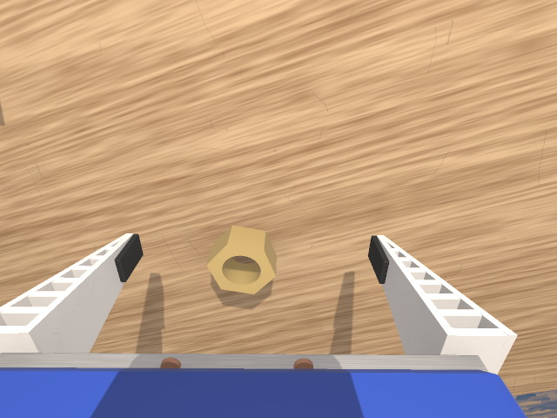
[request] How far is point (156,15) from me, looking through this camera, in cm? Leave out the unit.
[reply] 12.1
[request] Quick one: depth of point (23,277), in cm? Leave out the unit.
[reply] 19.6
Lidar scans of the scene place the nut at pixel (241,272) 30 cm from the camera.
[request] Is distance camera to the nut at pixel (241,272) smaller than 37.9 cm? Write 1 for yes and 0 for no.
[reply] 1
